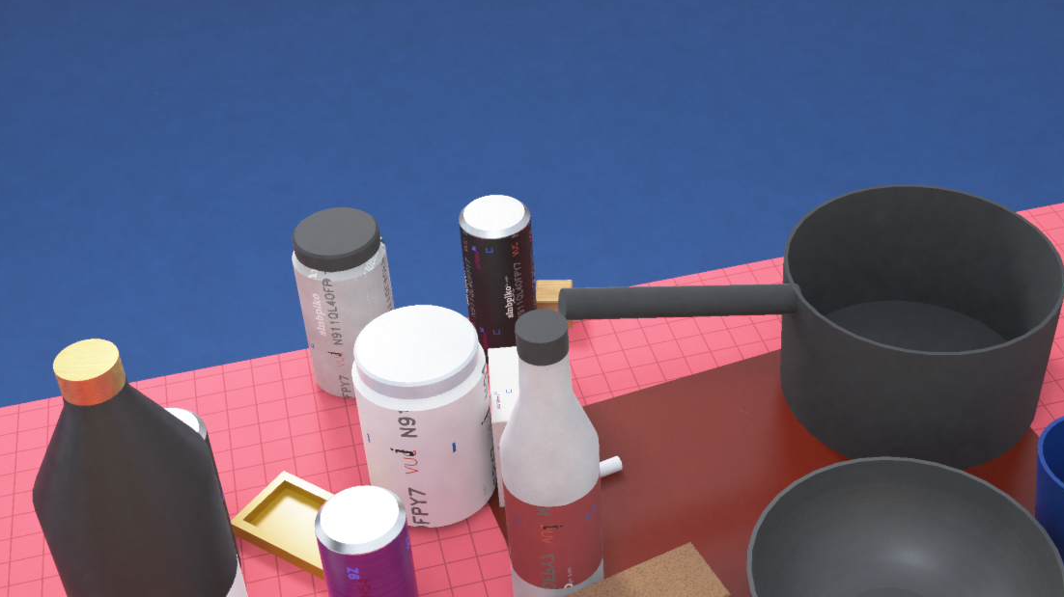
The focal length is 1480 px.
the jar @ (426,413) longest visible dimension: 0.153 m
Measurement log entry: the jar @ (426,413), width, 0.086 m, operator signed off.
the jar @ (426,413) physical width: 0.086 m
